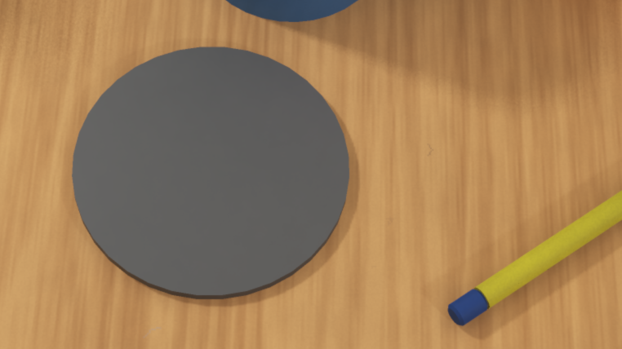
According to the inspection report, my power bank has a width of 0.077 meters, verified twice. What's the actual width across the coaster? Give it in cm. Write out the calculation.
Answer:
Distance ≈ 49.1 cm
Endpoints: (72, 172), (348, 172)
Size in pixels = 348 - 72 = 276 px
Focal length ≈ 1390 px
Actual size = distance × size in pixels / focal length = 49.1 × 276 / 1390 = 9.7 cm
